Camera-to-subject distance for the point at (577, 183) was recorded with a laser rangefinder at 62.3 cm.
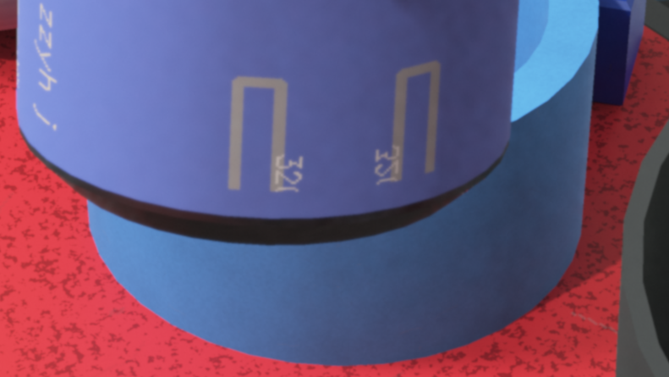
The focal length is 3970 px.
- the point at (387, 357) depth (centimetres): 61.2
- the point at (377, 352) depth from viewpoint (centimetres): 61.1
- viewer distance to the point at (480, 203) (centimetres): 60
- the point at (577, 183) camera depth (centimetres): 62.3
